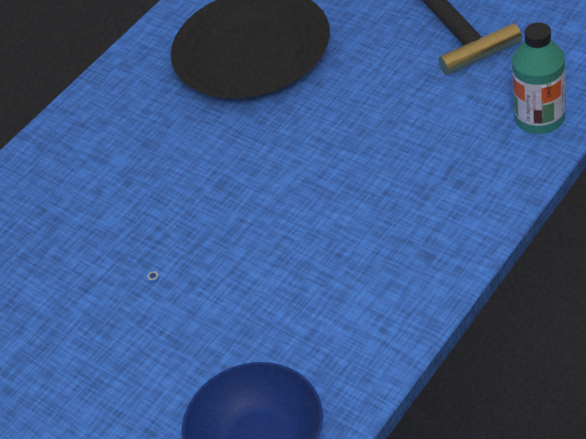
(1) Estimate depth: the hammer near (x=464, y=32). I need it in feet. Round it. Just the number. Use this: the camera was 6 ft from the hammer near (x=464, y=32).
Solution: 6
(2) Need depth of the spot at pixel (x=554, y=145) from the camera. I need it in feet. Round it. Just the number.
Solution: 6
